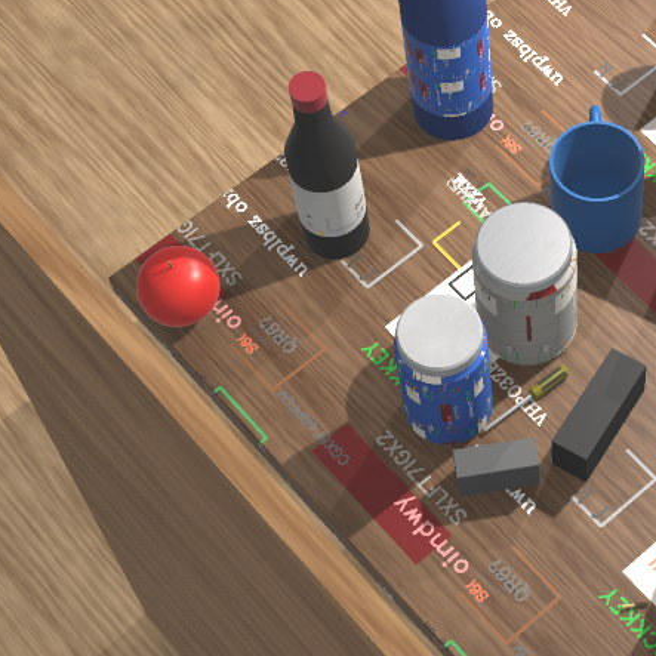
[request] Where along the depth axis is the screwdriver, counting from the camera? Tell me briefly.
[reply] The camera is separated from the screwdriver by 1.74 metres.
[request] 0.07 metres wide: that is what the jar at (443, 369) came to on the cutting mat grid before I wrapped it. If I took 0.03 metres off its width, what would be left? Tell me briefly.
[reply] It works out to 0.04 metres.
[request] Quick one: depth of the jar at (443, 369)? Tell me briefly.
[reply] The jar at (443, 369) sits 1.53 metres from the camera.
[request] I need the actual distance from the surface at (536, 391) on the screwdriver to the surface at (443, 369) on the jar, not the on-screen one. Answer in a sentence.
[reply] A string stretched from the surface at (536, 391) on the screwdriver to the surface at (443, 369) on the jar would measure 0.15 metres.
